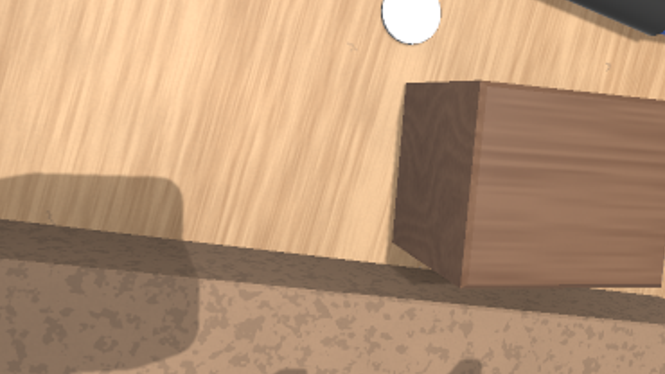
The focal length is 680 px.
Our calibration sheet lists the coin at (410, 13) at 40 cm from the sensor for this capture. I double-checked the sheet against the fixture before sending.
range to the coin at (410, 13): 40 cm
